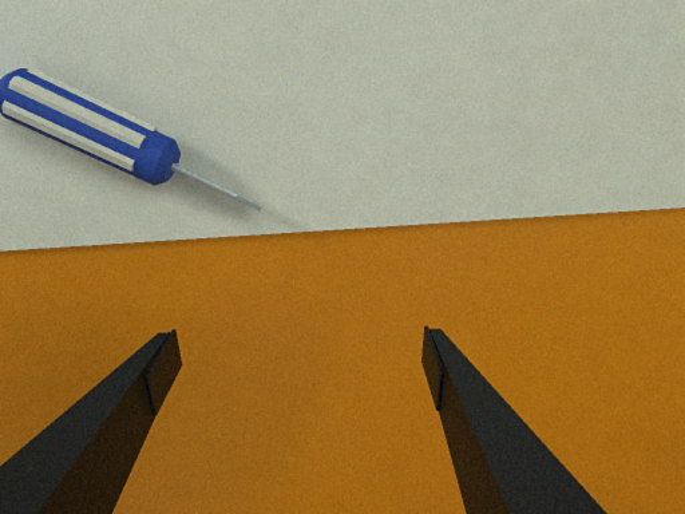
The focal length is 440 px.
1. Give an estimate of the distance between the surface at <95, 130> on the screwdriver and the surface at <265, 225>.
About 67 millimetres apart.
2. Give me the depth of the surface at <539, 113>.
Estimated at 164 millimetres.
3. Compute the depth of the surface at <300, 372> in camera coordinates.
Roughly 208 millimetres.
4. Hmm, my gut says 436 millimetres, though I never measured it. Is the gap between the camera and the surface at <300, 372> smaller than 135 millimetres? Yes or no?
no
